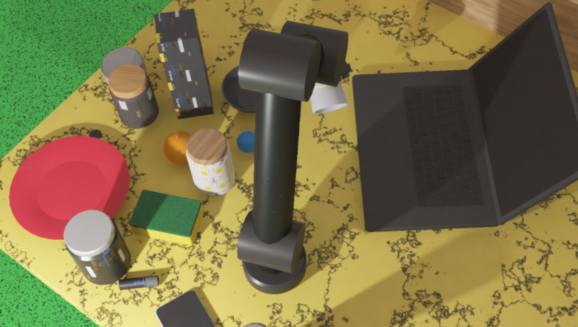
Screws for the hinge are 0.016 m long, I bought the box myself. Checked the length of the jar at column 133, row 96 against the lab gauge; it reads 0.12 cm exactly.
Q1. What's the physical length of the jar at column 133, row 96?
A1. I think there's been a mix-up: it looks like 0.12 m, not 0.12 cm.

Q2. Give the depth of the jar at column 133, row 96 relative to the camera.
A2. ~1.38 m

